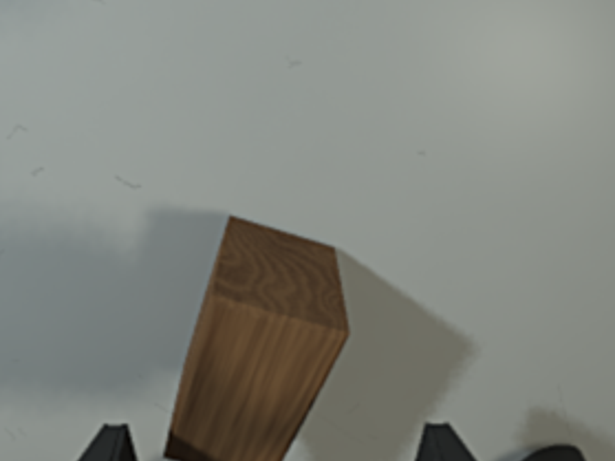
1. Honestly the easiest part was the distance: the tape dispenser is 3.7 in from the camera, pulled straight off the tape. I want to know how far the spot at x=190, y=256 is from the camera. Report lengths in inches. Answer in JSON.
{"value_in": 5.4}
